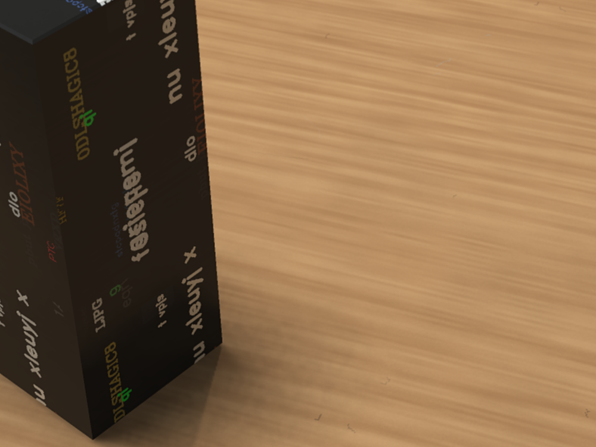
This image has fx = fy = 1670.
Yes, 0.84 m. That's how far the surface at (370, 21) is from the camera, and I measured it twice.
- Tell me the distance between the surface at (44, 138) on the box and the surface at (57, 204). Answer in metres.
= 0.027
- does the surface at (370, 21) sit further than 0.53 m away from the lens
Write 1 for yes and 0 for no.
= 1
